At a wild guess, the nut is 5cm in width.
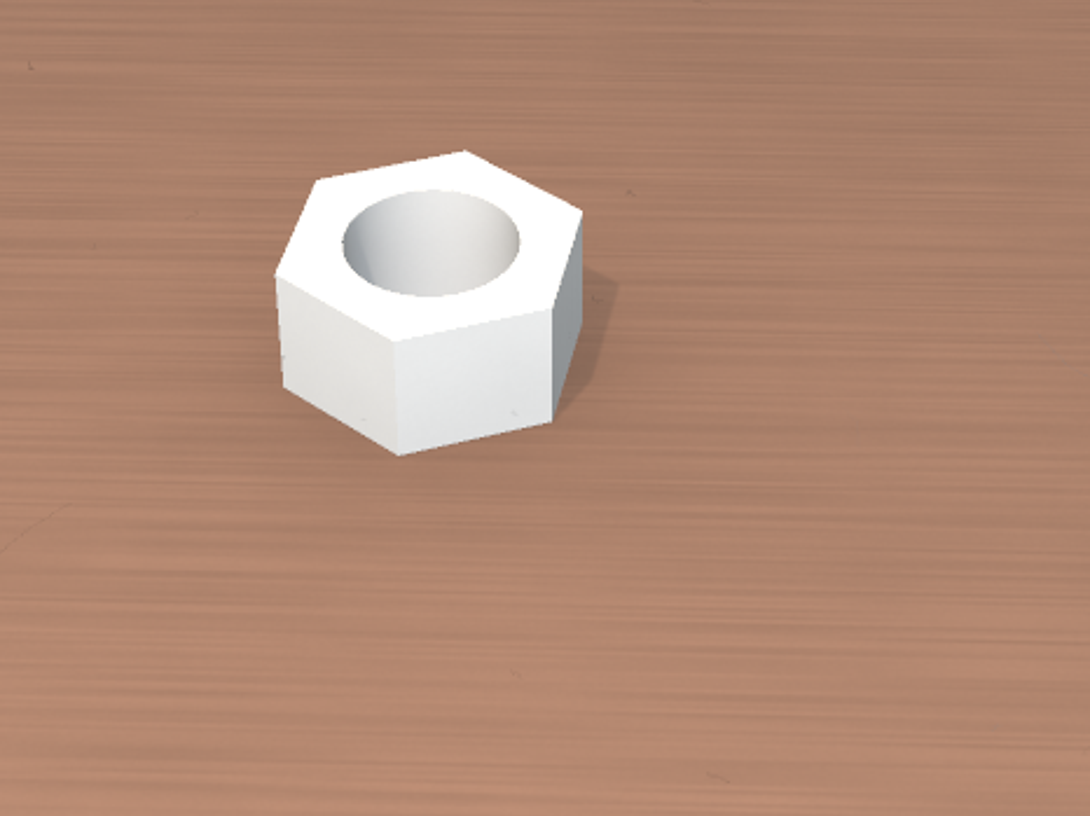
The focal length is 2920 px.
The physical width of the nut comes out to 4cm.
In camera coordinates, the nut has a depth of 39cm.
